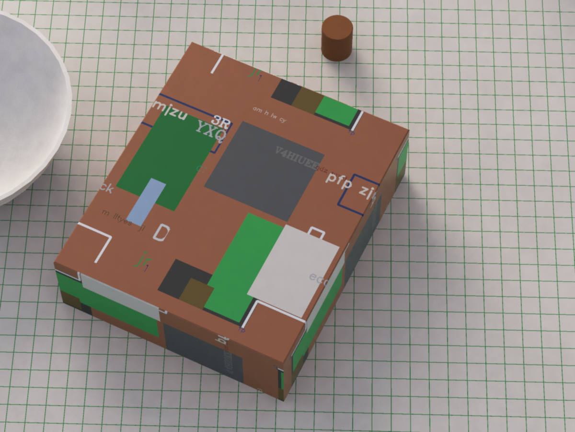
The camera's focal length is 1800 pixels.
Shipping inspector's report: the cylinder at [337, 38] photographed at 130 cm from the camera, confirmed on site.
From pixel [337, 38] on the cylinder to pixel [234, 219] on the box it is 19 cm.
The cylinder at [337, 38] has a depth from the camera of 130 cm.
